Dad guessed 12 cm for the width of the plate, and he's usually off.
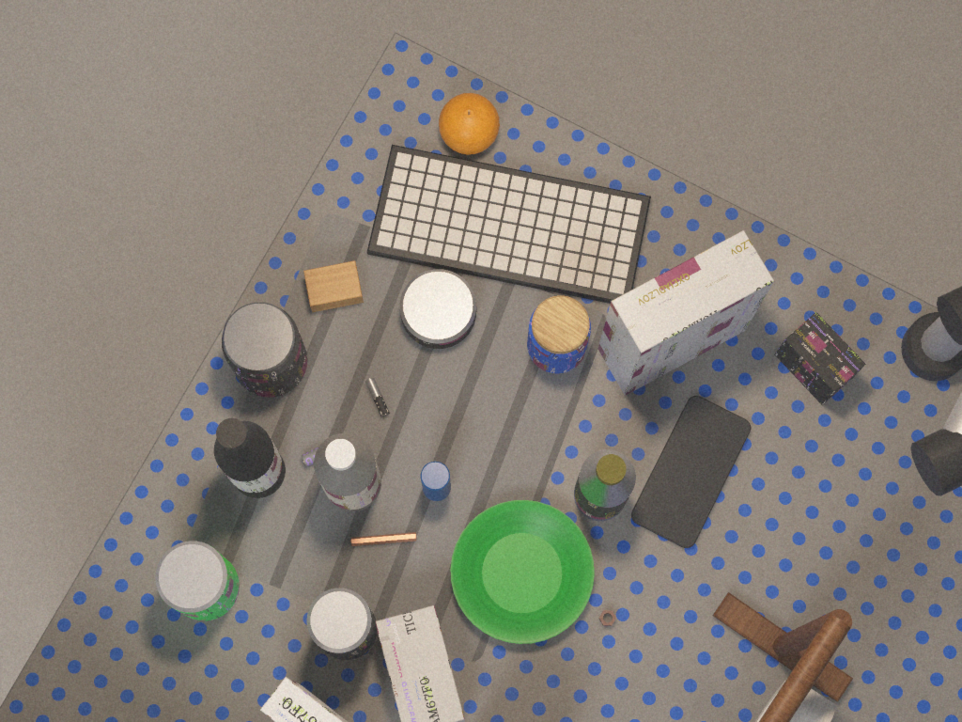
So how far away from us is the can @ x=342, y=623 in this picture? 190 cm
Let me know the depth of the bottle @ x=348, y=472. 189 cm
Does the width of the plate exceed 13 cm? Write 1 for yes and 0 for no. 1
